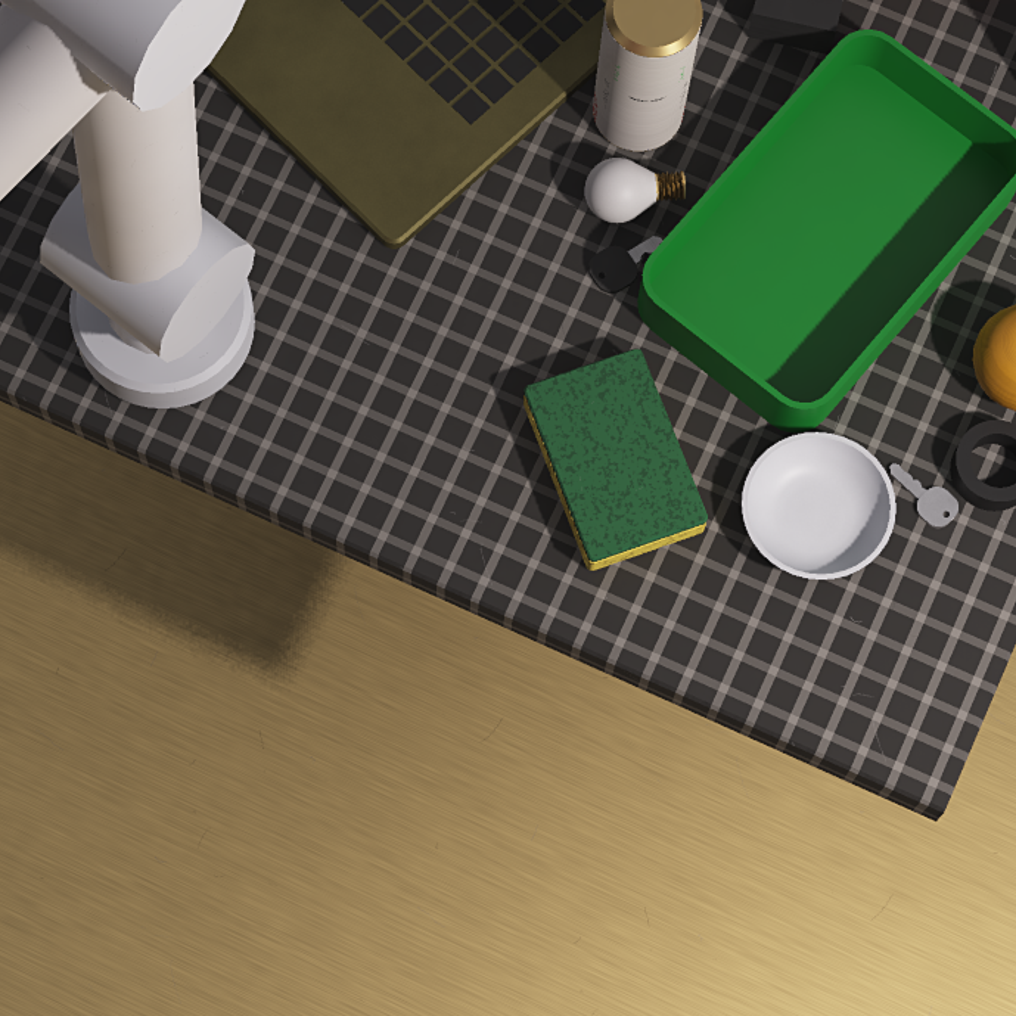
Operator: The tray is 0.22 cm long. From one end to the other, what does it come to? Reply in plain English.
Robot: About 0.22 m, going by the photo. Is 0.22 cm a typo?
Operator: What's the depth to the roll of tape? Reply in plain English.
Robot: I'd say 1.62 m.
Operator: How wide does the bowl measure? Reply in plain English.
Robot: Just about 0.08 m.
